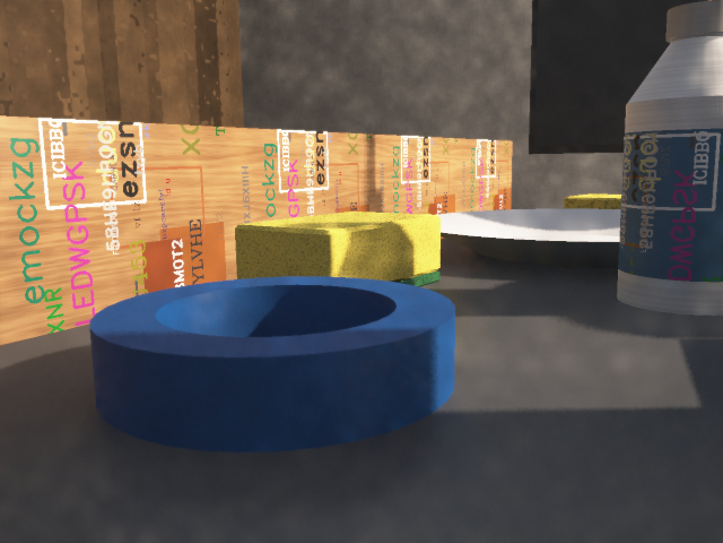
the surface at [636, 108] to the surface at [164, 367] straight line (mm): 246
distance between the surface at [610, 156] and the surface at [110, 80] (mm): 2436
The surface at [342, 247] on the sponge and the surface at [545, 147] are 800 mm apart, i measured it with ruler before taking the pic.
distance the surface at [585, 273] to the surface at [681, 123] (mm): 137
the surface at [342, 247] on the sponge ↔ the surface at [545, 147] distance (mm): 800
